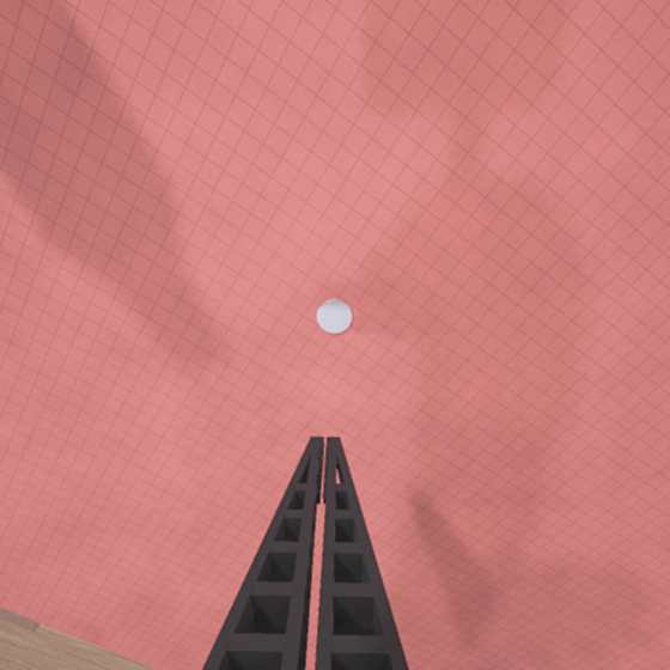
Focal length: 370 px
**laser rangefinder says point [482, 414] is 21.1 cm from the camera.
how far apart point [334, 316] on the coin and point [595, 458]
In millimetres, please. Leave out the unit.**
178

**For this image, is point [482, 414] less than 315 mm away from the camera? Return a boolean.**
true

